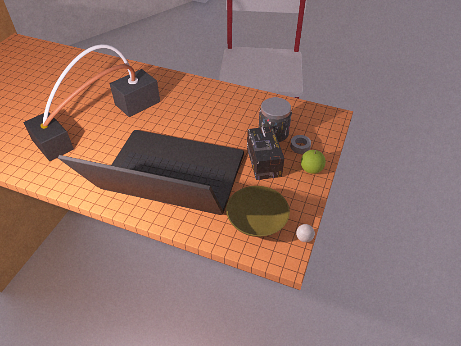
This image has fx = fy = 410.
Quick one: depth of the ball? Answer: That's 890 mm.
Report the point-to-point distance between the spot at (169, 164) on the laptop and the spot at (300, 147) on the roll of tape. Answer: Roughly 347 mm in a straight line.
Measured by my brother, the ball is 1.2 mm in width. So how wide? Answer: It looks closer to 38 mm, so I'd double-check that 1.2 mm.
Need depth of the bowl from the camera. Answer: Roughly 971 mm.
